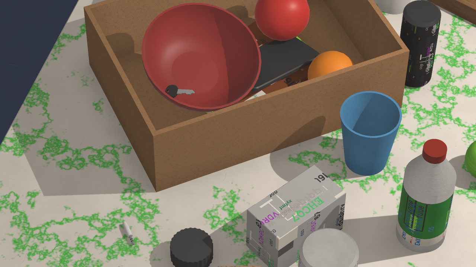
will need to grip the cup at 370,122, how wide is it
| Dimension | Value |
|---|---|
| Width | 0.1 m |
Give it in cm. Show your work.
True size = 10.0 cm (as stated)
Answer: 10.0 cm
